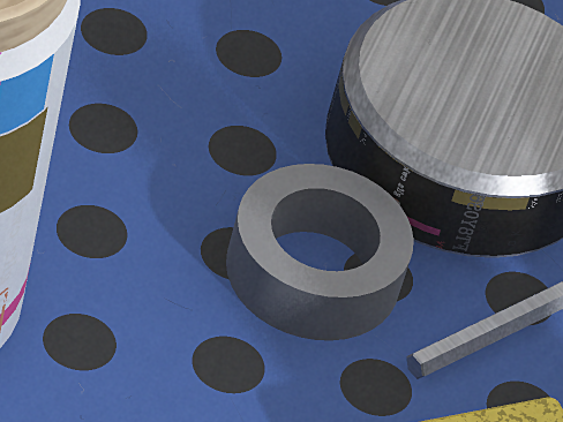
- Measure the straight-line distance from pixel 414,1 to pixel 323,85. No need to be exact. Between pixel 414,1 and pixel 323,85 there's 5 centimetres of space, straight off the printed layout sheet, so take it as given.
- 5 centimetres
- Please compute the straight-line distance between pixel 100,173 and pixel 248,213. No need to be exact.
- ~6 centimetres
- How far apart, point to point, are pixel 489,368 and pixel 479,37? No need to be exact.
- ~13 centimetres
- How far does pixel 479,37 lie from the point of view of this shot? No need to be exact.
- ~111 centimetres
